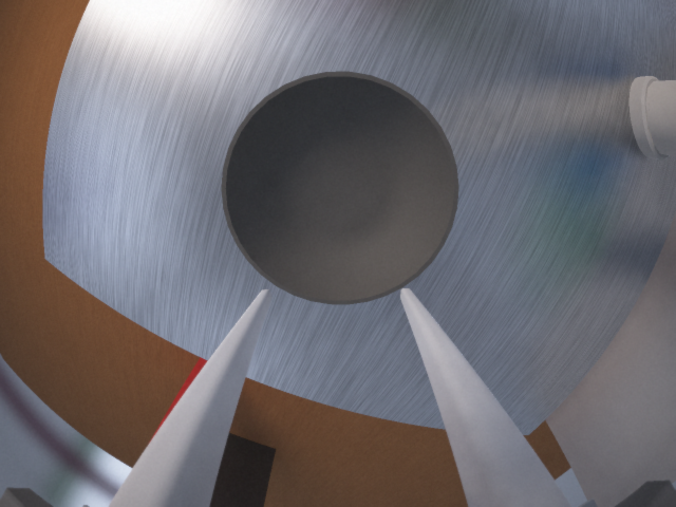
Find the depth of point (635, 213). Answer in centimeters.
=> 17.2
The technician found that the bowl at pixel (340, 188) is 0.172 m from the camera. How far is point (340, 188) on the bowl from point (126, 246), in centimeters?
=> 19.2
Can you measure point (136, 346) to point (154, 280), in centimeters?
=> 161
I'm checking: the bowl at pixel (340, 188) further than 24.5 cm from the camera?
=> nope
